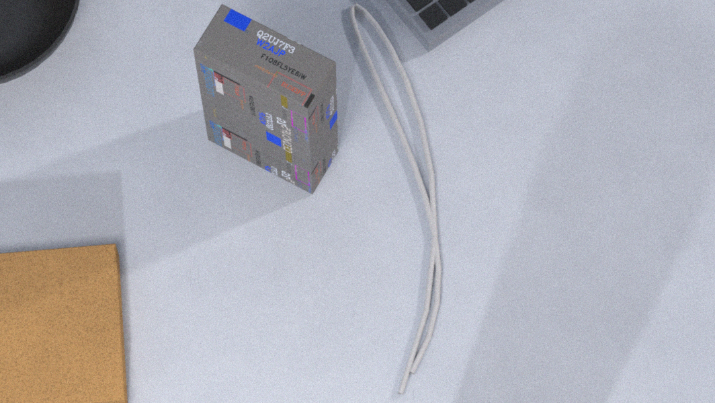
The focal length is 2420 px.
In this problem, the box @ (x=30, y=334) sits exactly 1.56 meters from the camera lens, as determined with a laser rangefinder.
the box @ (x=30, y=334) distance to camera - 1.56 meters
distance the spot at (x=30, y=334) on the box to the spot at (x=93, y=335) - 0.04 meters
